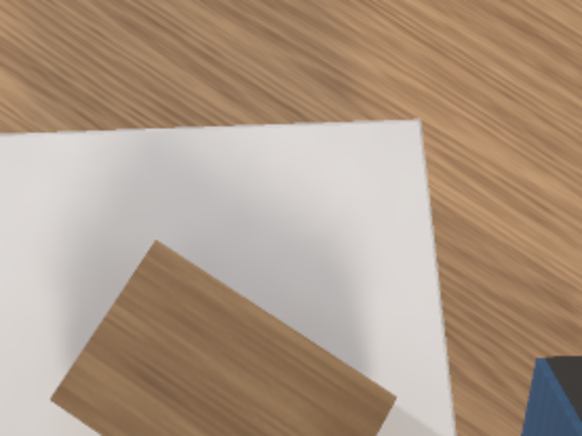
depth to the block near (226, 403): 5.6 inches
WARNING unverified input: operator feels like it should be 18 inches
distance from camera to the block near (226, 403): 5.6 inches
